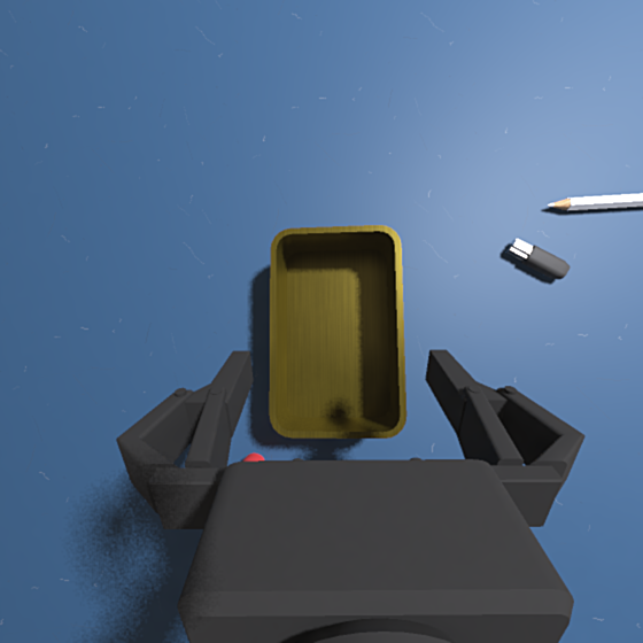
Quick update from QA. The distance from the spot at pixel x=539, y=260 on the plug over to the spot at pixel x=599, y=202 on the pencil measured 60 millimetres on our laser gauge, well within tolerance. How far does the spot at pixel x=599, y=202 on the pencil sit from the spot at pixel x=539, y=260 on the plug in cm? 6
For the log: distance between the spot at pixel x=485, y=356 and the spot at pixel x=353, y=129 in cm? 20.1
